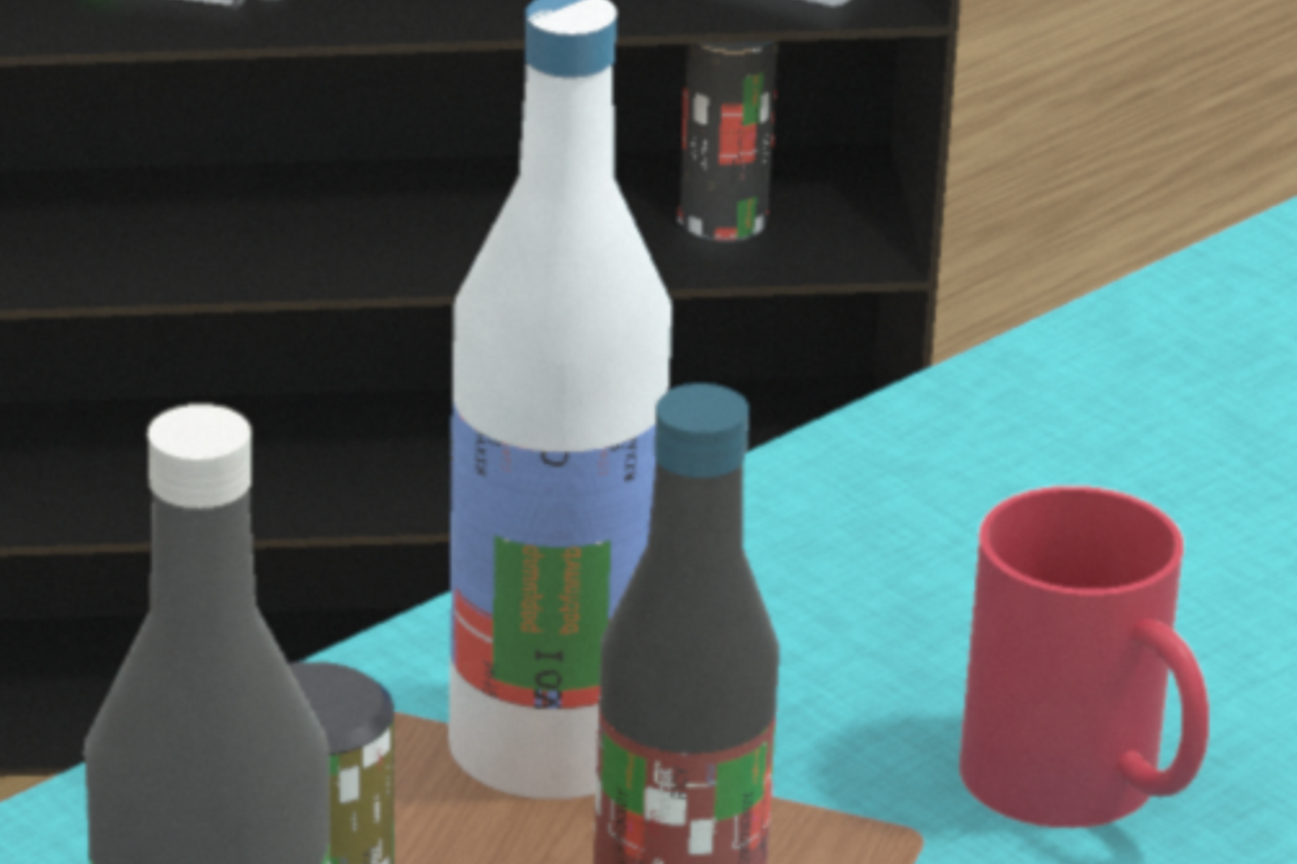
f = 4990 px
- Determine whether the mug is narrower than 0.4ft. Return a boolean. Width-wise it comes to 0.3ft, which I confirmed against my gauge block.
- true
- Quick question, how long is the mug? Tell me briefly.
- 0.4ft.
